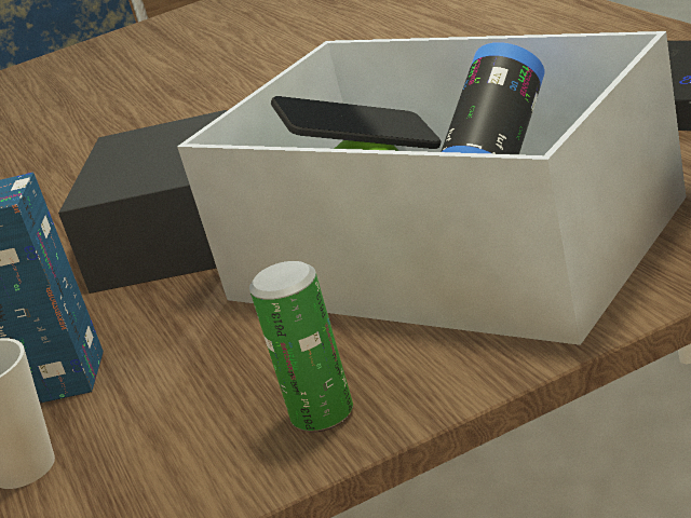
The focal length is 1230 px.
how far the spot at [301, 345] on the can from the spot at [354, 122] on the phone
300 mm

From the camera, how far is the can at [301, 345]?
946 mm

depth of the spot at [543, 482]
2112 mm

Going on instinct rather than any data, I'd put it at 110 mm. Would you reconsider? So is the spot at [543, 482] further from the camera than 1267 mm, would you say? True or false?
true

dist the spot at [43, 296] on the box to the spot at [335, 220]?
265 mm

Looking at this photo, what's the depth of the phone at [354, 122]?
1168 mm

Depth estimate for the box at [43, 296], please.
1081 mm

